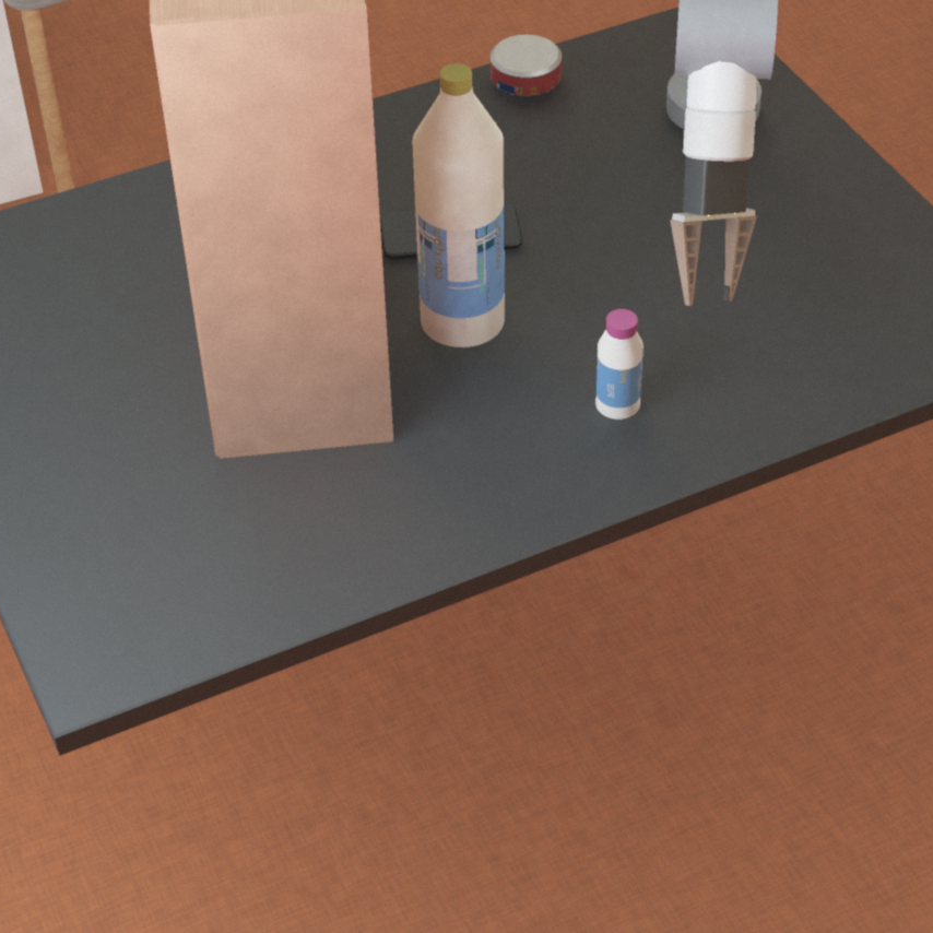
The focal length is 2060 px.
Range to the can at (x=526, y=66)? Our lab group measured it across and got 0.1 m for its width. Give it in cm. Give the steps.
True span ≈ 10.0 cm (from the question)
Edge pixels: (491, 66), (561, 66)
Apparent span = 561 - 491 = 70 px
Depth = focal length · true span / apparent span = 2060 · 10.0 / 70 = 294.3 cm
